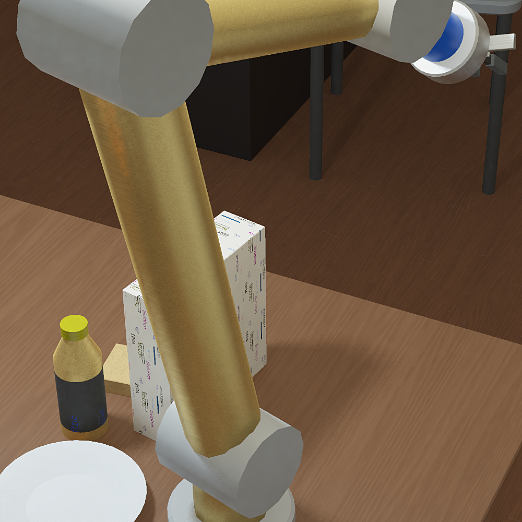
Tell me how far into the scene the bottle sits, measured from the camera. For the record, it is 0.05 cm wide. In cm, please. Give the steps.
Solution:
0.05 cm can't be right, so I'll go by the picture.
Actual size: about 5.3 cm
Endpoints: (55, 380), (103, 375)
Size in the image = sqrt((103 - 55)^2 + (380 - 375)^2) = 48 px
Focal length: about 1480 px
Depth = focal length * actual size / size in the image = 1480 * 5.3 / 48 = 163.4 cm
